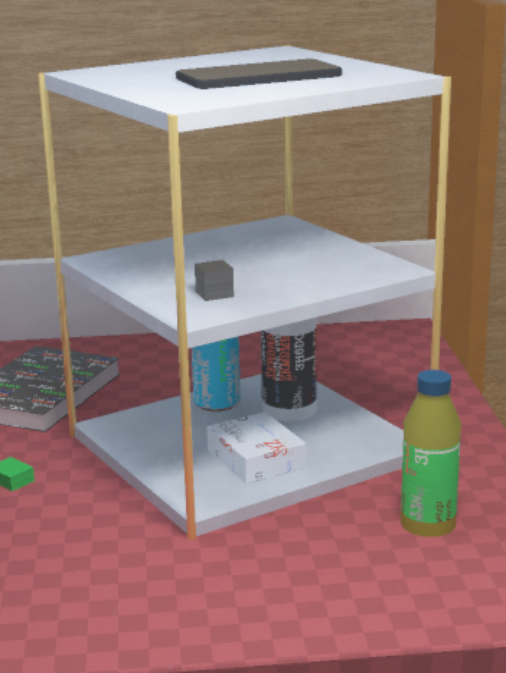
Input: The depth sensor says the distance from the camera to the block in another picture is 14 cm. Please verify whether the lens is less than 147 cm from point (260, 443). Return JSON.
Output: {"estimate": true}
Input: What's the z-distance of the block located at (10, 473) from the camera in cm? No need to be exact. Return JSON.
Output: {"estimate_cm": 123}
